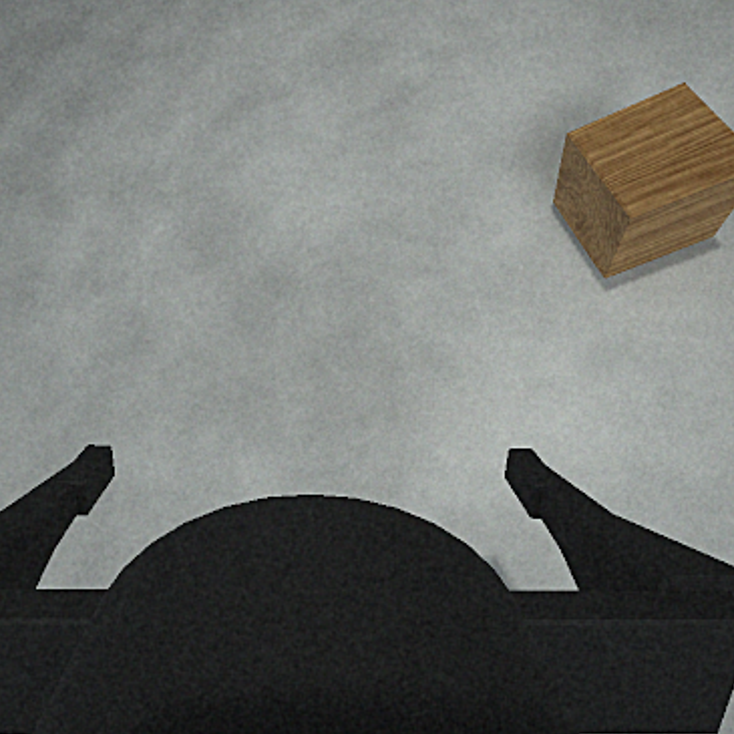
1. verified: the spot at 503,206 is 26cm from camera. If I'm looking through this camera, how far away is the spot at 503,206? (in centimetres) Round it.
The camera is 26cm from the spot at 503,206.
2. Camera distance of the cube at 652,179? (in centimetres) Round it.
The camera is 20cm from the cube at 652,179.
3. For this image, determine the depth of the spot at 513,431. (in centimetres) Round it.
22cm.
